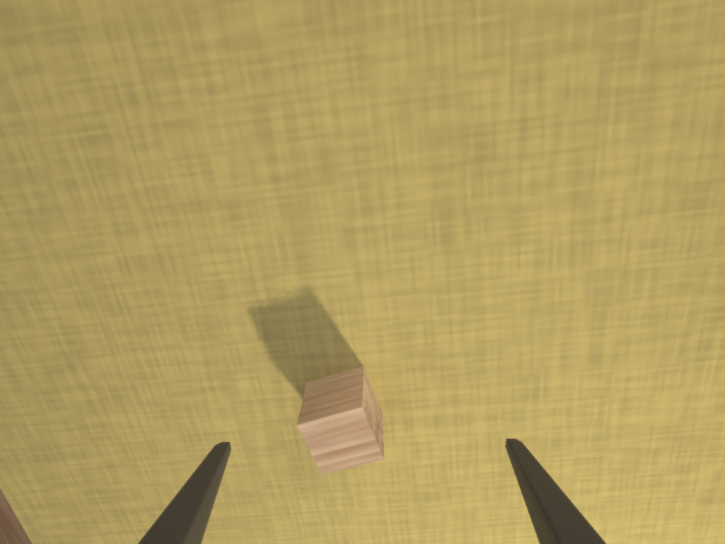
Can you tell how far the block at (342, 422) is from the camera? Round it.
22 cm
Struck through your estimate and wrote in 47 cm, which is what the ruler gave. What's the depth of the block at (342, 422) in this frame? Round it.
47 cm
